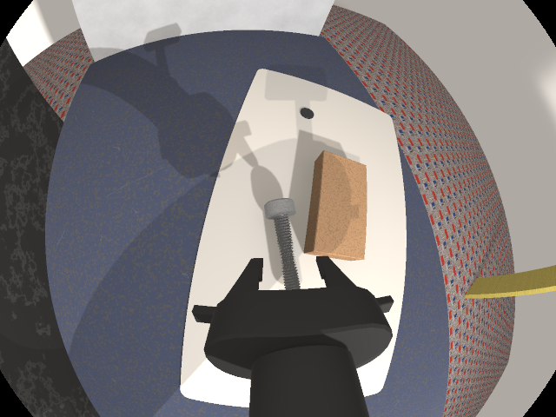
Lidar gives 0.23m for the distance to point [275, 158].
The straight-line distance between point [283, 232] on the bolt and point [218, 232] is 0.065m.
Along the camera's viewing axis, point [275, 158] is 0.23m out.
